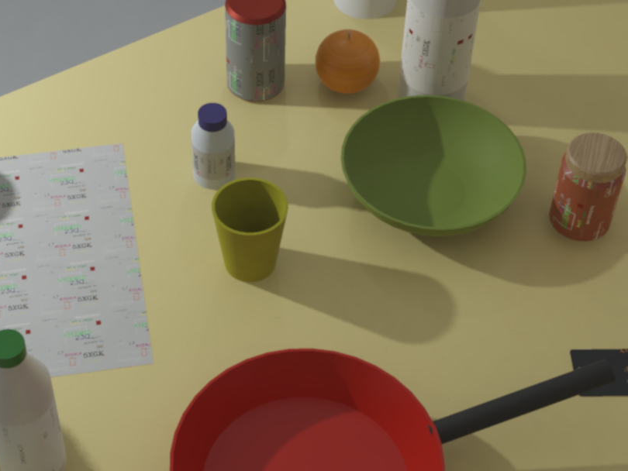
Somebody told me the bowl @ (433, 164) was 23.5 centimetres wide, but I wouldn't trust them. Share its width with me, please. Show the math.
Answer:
Distance from the camera ≈ 144.6 cm
Endpoints: (342, 165), (526, 165)
Size in the image = 526 − 342 = 184 px
Focal length ≈ 1390 px
Real size = distance from the camera × size in the image / focal length = 144.6 × 184 / 1390 = 19.1 cm
